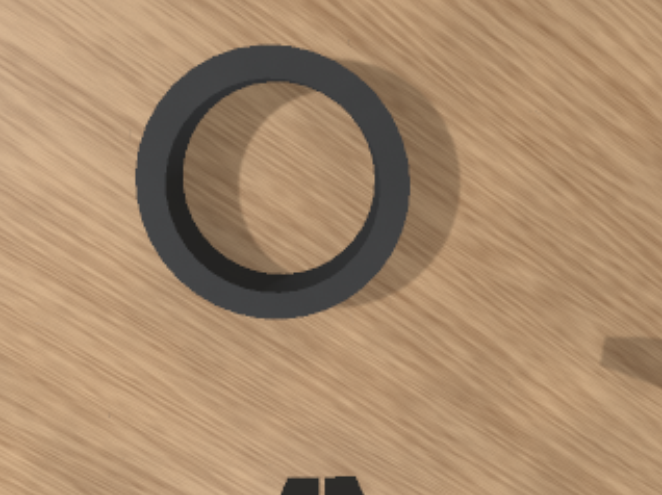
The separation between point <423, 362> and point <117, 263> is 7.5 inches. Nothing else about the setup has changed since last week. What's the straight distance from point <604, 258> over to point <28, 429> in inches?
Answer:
14.4 inches
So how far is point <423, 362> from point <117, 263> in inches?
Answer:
7.5 inches
